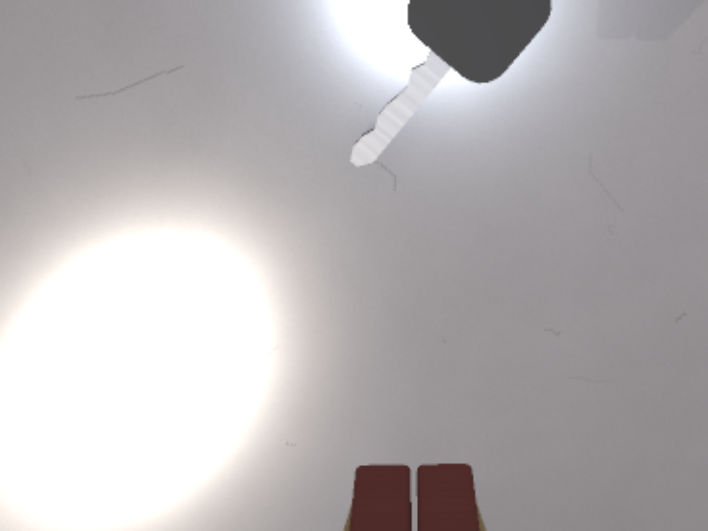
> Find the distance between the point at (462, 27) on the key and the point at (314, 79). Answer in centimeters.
3.4 centimetres.
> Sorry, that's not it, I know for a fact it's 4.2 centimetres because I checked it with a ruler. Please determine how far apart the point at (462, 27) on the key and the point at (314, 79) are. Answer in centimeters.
4.2 centimetres.
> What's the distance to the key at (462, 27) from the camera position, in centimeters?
17.8 centimetres.
